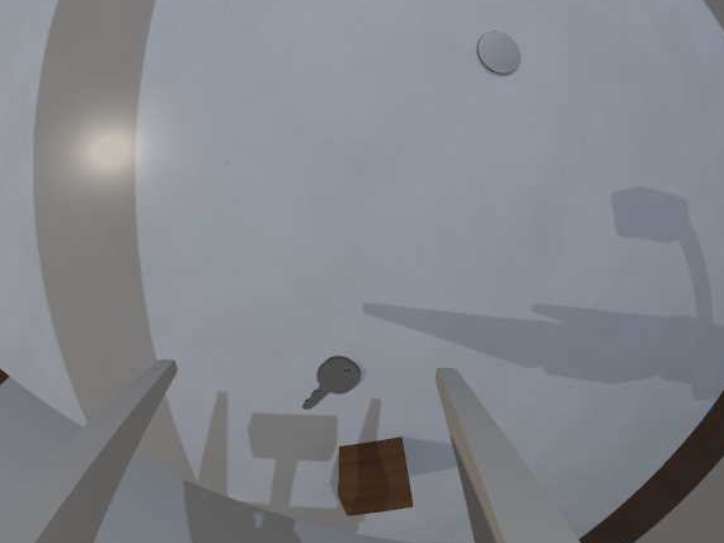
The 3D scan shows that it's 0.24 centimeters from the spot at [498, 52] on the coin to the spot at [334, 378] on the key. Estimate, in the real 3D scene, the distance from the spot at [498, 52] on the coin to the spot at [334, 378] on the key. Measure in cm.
That 0.24 centimeters doesn't fit this picture. I'd estimate 20.7 centimeters.
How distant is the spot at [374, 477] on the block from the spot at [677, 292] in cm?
27.7 centimeters
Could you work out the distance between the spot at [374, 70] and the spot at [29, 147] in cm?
22.4 centimeters
